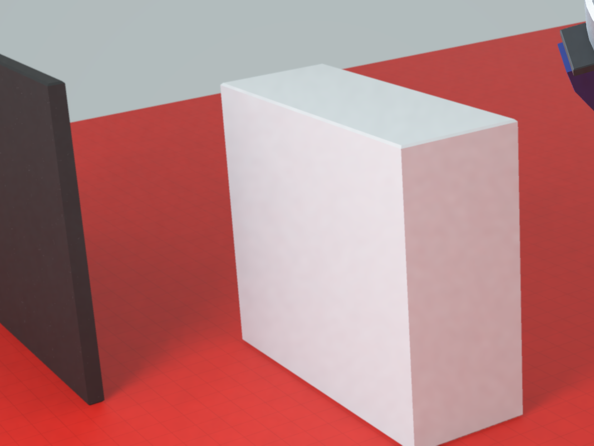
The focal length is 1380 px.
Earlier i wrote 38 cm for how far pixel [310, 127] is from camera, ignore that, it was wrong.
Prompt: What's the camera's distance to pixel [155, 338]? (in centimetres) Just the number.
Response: 290.4

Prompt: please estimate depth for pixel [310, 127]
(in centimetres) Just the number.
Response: 241

